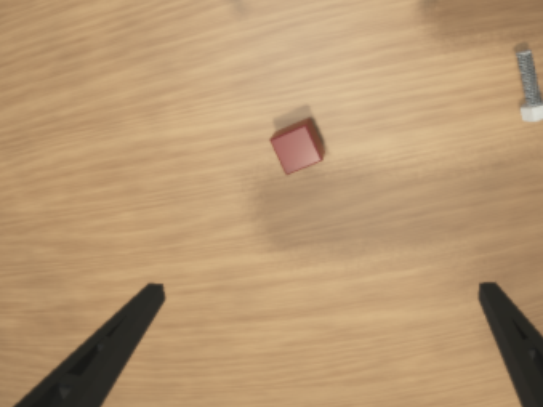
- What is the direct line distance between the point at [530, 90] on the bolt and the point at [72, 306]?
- 13.8 inches.
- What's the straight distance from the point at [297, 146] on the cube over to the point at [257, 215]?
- 2.4 inches.
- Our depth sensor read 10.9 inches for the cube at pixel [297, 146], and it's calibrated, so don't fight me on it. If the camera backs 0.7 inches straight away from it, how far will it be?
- 11.6 inches.
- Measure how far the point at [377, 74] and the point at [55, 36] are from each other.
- 8.1 inches.
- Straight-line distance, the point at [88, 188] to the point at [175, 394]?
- 6.8 inches.
